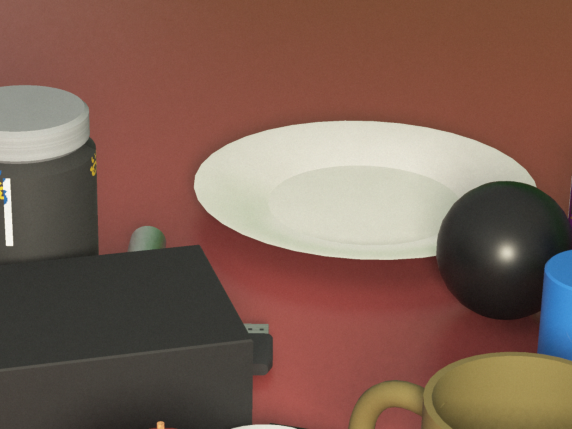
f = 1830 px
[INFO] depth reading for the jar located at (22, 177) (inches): 31.2
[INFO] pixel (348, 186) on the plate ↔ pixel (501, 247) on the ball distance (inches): 7.2
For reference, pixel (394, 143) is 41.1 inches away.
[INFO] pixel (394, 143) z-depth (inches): 41.1
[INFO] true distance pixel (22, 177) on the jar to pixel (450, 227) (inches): 7.9
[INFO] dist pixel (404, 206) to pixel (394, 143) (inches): 2.8
